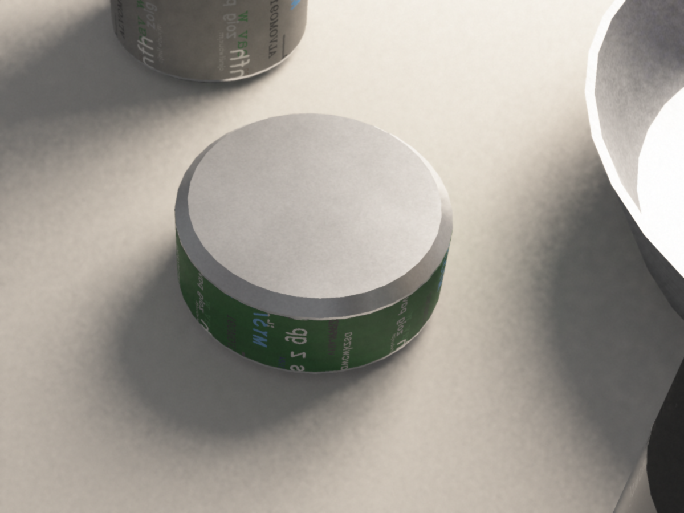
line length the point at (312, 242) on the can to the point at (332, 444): 5.9 cm
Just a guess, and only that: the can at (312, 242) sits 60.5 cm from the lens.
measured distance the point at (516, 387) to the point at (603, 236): 7.4 cm
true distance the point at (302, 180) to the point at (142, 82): 10.6 cm
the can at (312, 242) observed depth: 37.6 cm
